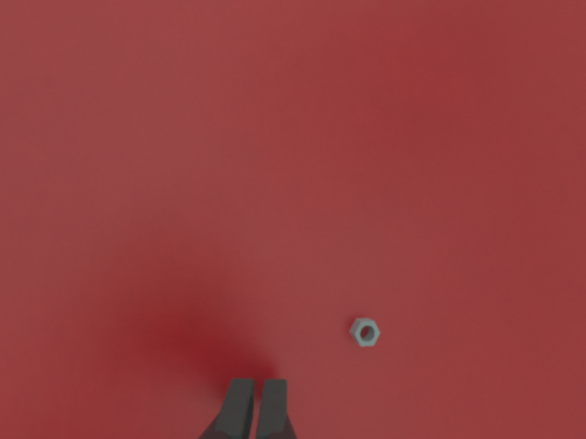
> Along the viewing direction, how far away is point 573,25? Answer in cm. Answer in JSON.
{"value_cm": 17.9}
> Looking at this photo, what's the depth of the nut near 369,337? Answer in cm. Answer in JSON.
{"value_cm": 14.2}
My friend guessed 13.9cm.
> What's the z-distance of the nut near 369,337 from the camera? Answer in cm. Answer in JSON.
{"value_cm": 14.2}
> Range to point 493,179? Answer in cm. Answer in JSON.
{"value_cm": 16.3}
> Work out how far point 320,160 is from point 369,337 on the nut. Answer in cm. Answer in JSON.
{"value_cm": 7.4}
